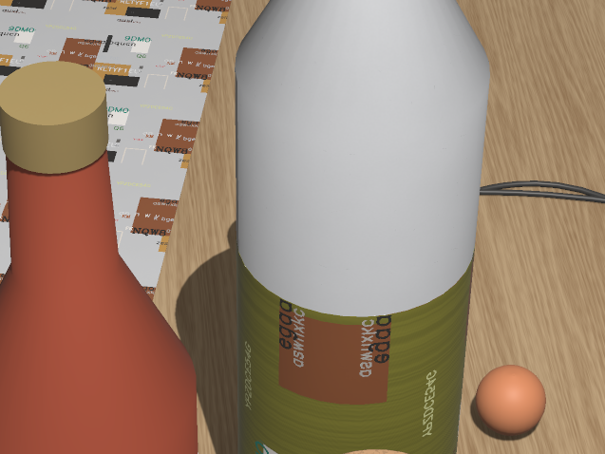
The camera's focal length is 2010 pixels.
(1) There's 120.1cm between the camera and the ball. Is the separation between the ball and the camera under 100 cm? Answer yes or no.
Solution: no
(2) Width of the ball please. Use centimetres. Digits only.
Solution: 4.2
